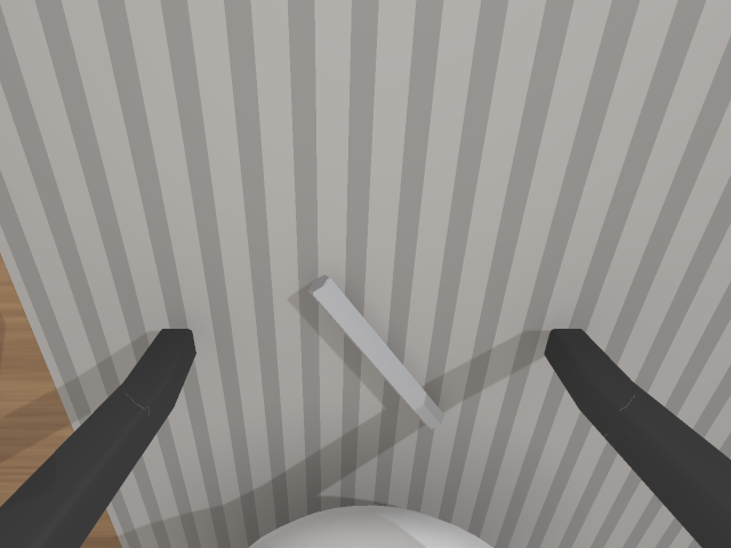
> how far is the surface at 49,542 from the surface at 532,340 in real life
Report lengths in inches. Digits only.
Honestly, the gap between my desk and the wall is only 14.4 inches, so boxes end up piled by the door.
4.9
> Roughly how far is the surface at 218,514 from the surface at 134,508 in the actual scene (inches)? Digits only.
1.3
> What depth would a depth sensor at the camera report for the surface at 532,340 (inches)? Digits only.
5.5
